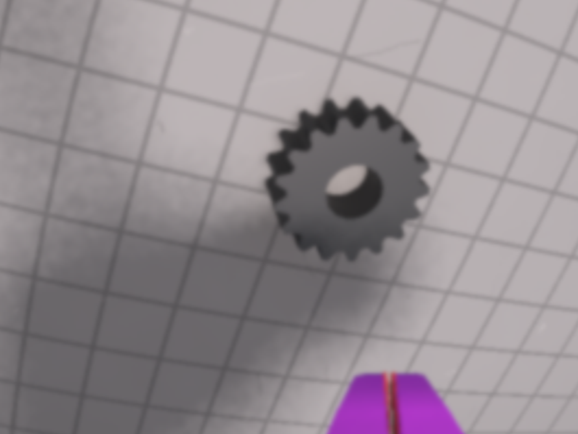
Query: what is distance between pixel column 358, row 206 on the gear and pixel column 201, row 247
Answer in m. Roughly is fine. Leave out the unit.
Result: 0.04
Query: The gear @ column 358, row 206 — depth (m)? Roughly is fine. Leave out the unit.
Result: 0.16
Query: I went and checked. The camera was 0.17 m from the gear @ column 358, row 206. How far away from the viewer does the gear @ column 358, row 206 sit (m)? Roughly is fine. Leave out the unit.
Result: 0.17
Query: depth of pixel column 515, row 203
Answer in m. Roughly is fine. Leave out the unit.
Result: 0.19
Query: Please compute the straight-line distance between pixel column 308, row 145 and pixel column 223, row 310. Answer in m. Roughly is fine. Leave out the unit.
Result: 0.06
